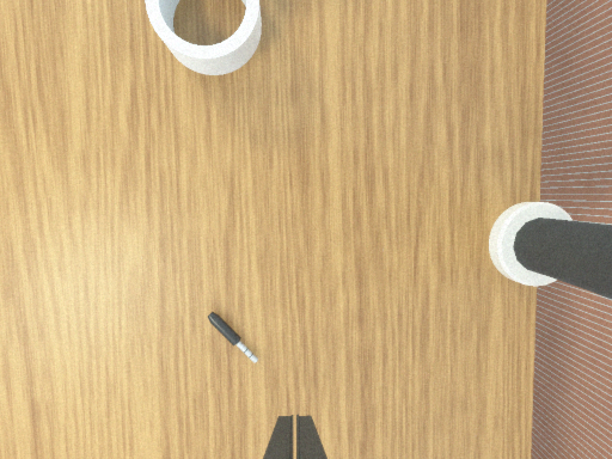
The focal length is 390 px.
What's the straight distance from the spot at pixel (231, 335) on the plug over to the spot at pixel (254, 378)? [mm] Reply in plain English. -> Around 58 mm.
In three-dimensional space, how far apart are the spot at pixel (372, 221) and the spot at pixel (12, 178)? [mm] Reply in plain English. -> Close to 366 mm.
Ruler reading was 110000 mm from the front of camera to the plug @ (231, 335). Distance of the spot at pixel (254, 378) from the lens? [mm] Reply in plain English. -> It's roughly 420 mm from the lens.
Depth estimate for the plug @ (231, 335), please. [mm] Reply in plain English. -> About 403 mm, going by the photo. Is 110000 mm a typo?
